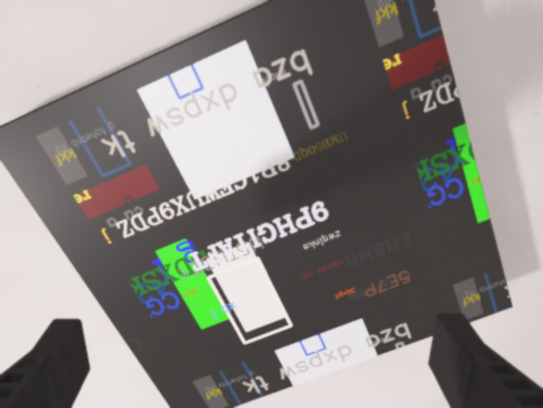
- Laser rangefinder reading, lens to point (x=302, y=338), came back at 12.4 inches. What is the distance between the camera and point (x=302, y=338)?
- You said it's 12.4 inches.
